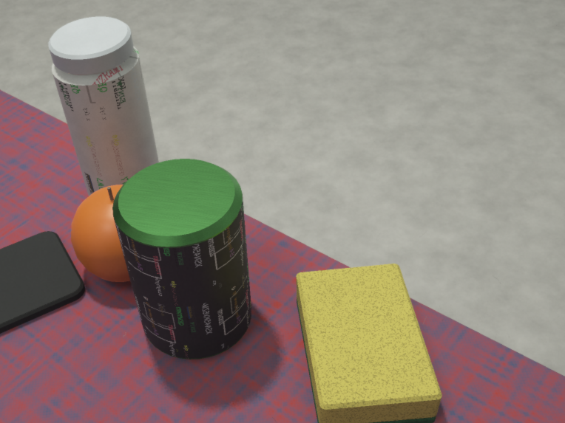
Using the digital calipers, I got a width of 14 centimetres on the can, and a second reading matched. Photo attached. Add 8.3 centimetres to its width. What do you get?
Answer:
Going by the figure you gave, it's 22.3 centimetres.
